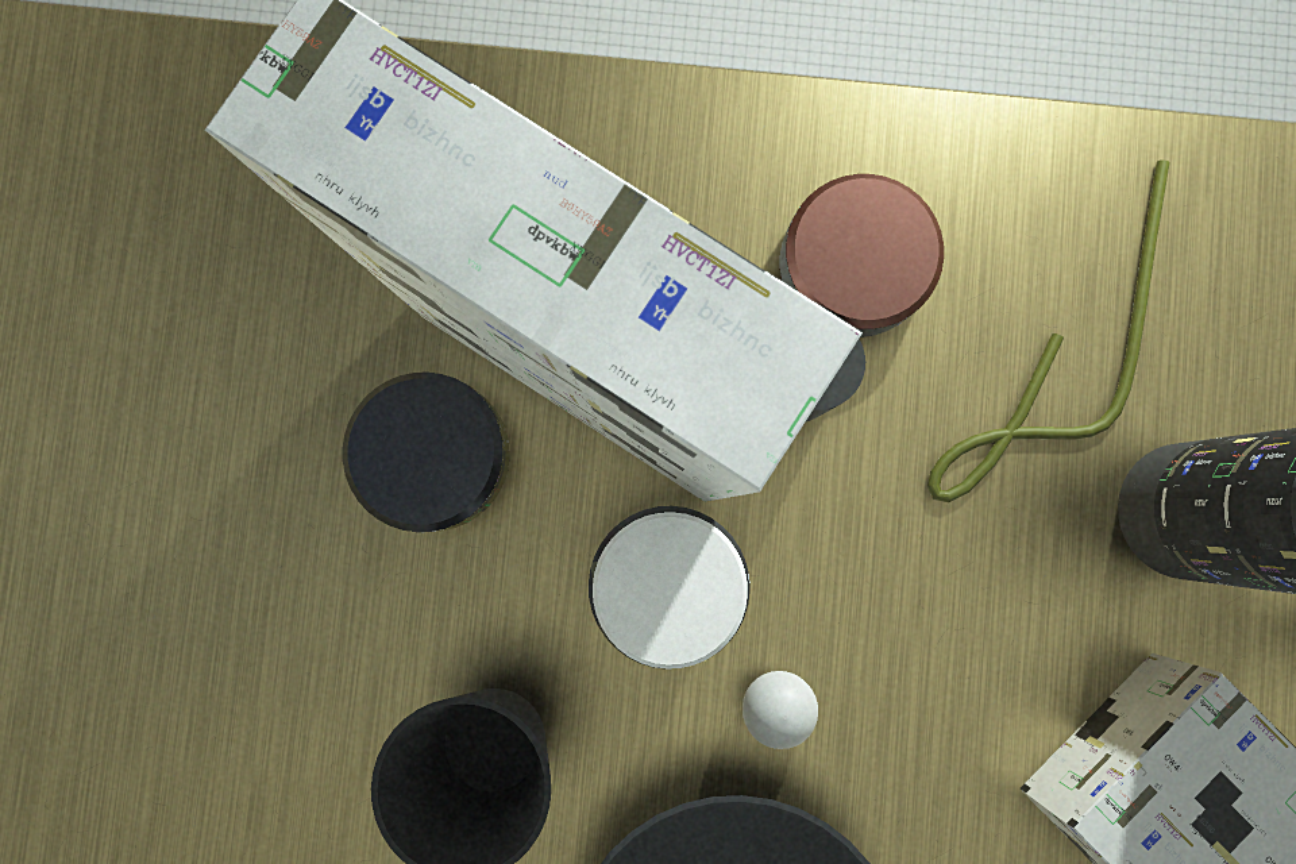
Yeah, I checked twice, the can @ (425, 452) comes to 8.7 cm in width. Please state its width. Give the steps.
True size ≈ 8.7 cm (your figure)
No estimate is needed, so the answer is 8.7 cm.
